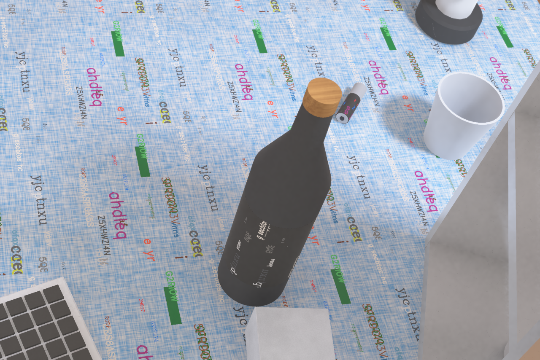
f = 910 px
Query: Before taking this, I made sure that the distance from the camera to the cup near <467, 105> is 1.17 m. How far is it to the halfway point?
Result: 0.585 m
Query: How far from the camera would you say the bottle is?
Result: Approx. 0.825 m
